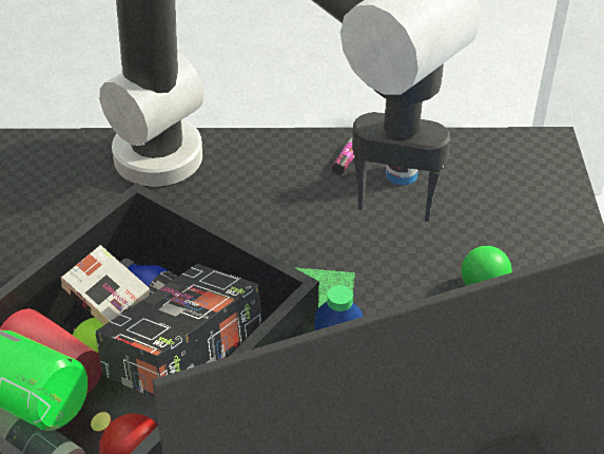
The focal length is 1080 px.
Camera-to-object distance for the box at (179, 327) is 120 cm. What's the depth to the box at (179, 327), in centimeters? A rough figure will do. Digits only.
120
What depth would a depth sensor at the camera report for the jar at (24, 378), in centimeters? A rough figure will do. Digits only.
115
